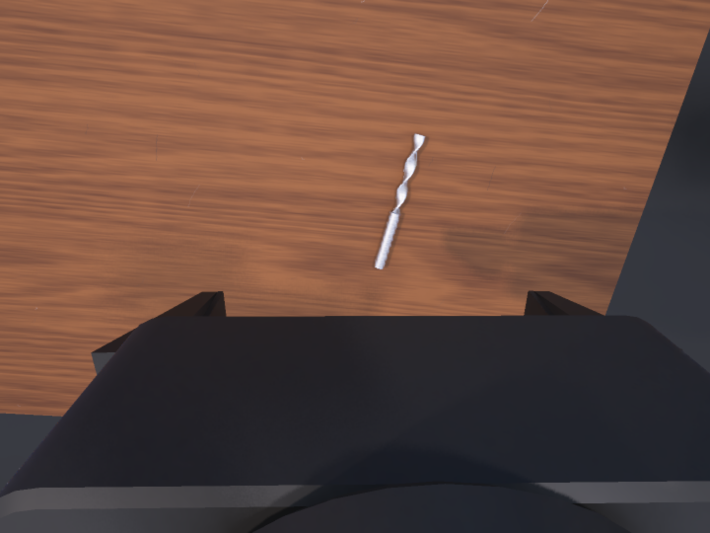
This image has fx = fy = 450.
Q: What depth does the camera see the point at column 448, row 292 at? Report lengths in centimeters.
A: 33.5
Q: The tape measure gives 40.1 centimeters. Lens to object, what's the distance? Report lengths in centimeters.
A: 40.1
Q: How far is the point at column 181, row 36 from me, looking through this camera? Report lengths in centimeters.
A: 31.4
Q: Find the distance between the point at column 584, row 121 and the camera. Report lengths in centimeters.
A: 34.5
